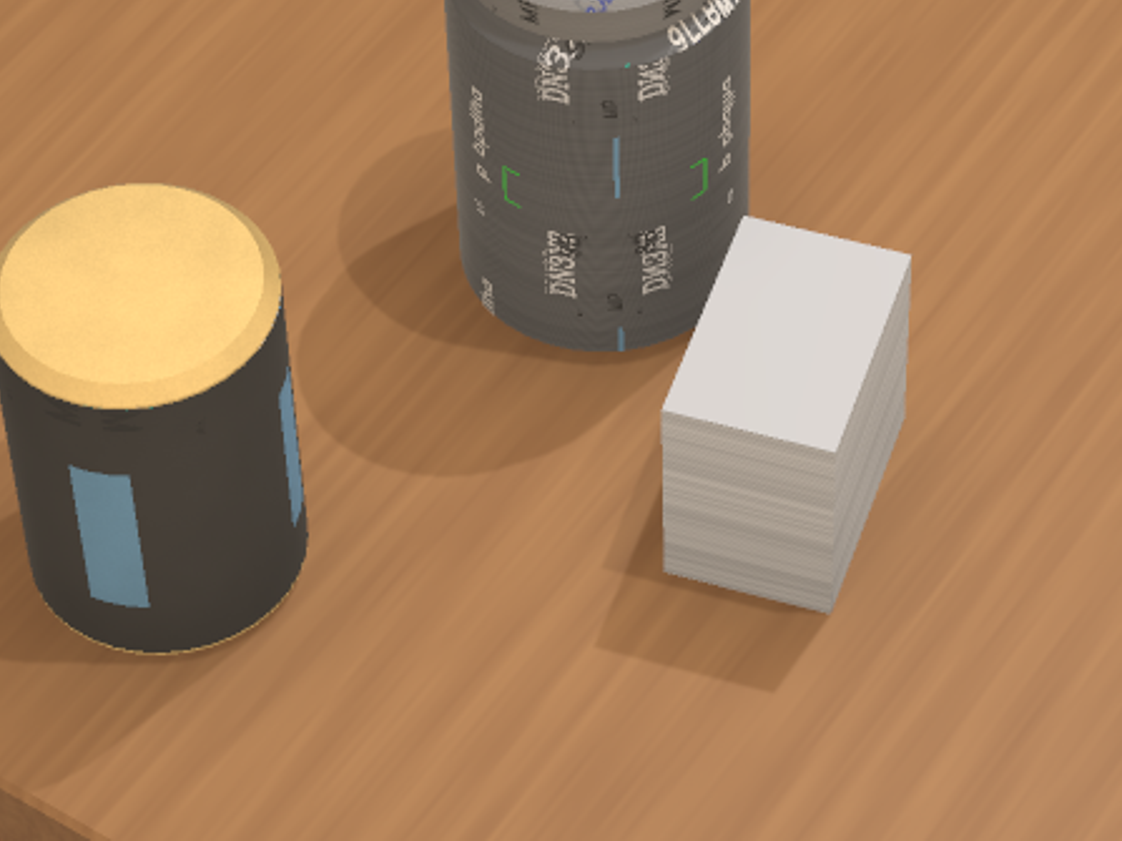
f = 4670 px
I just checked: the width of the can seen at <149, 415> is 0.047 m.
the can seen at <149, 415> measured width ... 0.047 m
